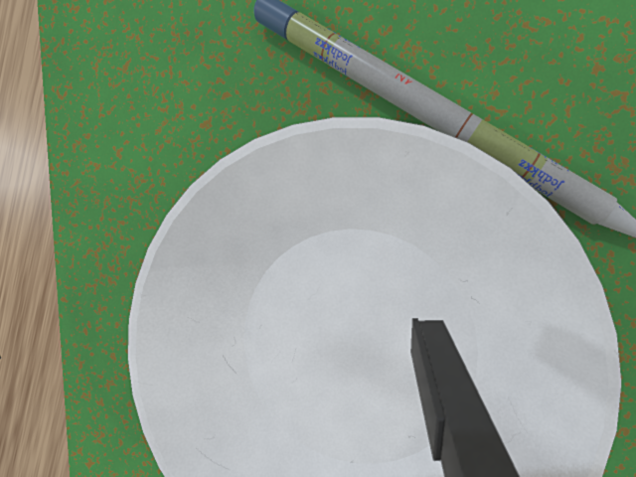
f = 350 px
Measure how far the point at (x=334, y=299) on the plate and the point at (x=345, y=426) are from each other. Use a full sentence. Measured point to point, the point at (x=334, y=299) on the plate and the point at (x=345, y=426) are 4.6cm apart.
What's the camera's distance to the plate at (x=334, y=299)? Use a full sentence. The z-distance from the camera to the plate at (x=334, y=299) is 12.4cm.
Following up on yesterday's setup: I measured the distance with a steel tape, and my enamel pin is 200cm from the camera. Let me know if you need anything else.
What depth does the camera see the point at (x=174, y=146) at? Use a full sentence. The range from the camera to the point at (x=174, y=146) is 14.5cm.
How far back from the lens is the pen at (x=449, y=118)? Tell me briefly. The depth at the pen at (x=449, y=118) is 10.5cm.
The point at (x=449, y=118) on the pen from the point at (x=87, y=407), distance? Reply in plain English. Straight-line distance, the point at (x=449, y=118) on the pen to the point at (x=87, y=407): 18.6cm.
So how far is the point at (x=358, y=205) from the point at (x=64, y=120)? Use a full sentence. A straight line from the point at (x=358, y=205) to the point at (x=64, y=120) would be 13.2cm long.
